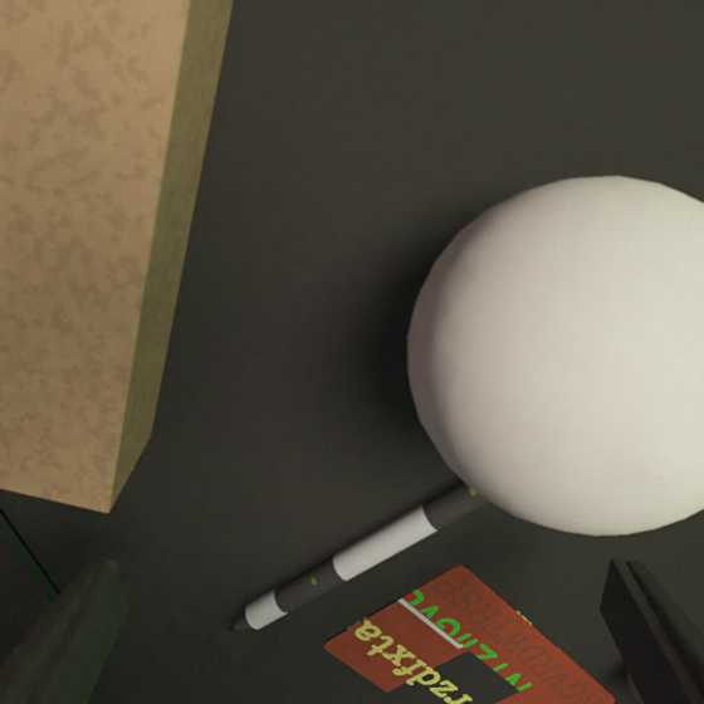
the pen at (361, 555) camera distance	15 centimeters
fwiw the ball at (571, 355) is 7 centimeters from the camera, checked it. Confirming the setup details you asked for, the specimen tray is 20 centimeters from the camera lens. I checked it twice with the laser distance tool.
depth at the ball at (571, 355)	7 centimeters
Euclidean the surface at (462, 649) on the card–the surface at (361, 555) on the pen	6 centimeters
